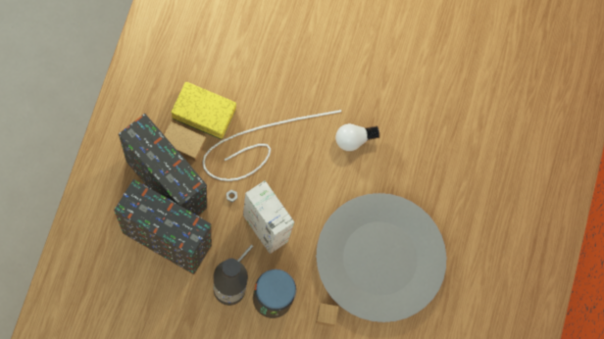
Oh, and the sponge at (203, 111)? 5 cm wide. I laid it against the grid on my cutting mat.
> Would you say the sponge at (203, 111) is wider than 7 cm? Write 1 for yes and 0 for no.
0
